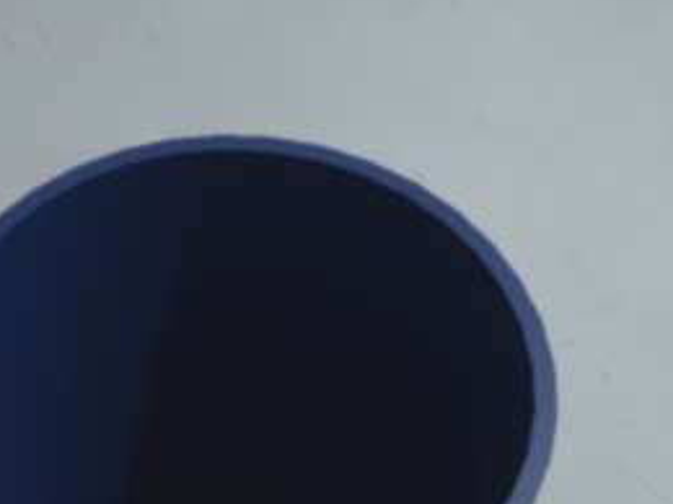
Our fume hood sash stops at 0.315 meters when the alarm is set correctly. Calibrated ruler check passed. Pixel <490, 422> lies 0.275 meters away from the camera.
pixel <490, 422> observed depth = 0.275 meters
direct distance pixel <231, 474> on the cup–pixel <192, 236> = 0.055 meters
